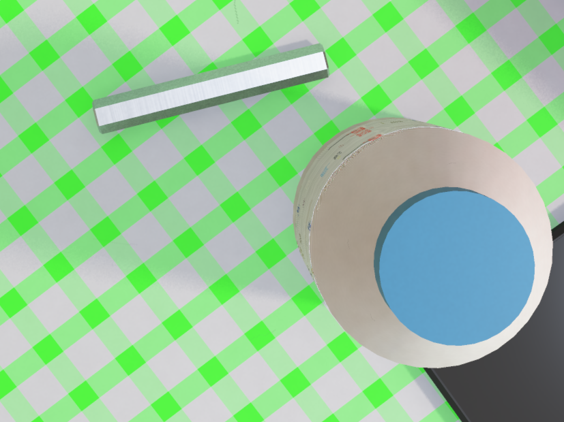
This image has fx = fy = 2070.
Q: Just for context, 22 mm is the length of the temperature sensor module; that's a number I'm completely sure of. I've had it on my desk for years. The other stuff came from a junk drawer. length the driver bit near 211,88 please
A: about 61 mm
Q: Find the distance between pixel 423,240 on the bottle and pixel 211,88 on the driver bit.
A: about 139 mm
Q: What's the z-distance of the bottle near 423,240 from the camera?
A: about 398 mm
